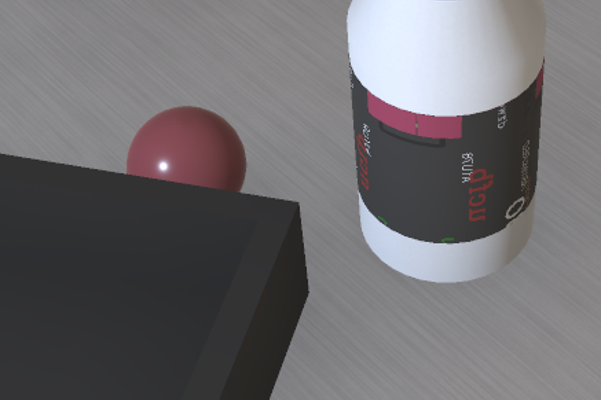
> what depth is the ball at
around 32.6 centimeters
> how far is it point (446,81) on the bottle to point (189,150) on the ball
around 7.8 centimeters
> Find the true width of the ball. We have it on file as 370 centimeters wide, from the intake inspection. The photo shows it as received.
About 2.8 centimeters, going by the photo. Is 370 centimeters a typo?
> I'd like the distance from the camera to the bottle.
around 28.5 centimeters
